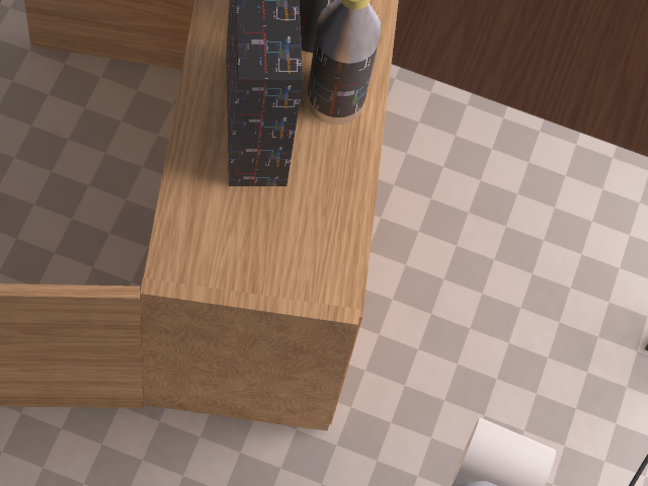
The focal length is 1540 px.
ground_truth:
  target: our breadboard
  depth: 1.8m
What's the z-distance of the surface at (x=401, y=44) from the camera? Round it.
The depth is 3.2m.
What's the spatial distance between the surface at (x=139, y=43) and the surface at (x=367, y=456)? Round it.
0.6m or so.
